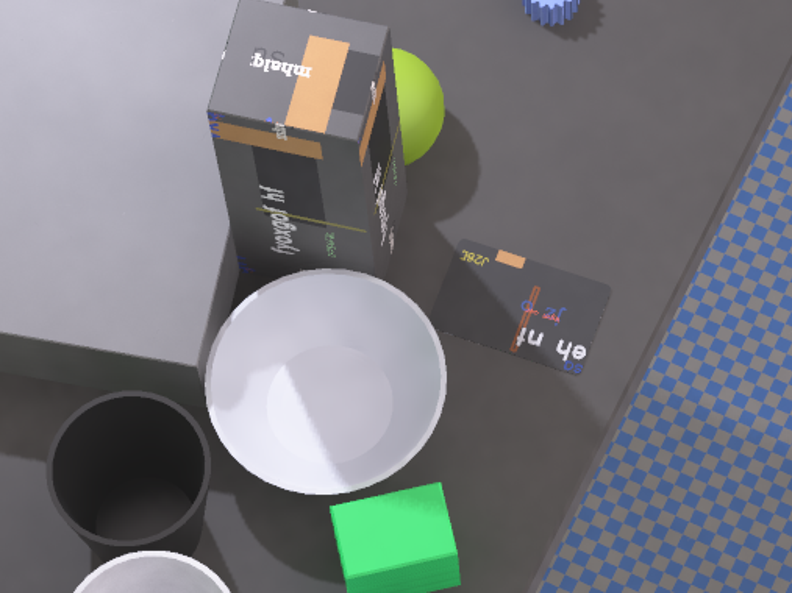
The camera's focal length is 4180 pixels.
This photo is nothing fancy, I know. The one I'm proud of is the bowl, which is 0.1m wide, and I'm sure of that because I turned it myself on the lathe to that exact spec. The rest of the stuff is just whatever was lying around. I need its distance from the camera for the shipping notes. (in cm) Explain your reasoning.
Real size = 10.0 cm (as stated)
Edges: (205, 381), (445, 381)
Apparent size = 445 − 205 = 240 px
Distance from the camera = focal length × real size ÷ apparent size = 4180 × 10.0 ÷ 240 = 174.2 cm
